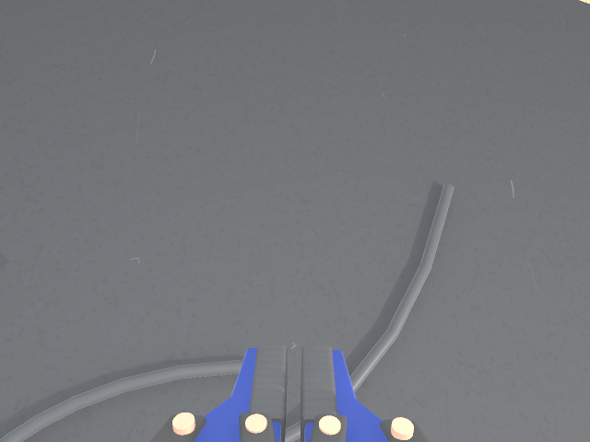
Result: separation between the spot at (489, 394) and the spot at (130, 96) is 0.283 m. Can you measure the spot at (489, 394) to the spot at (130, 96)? 0.283 m
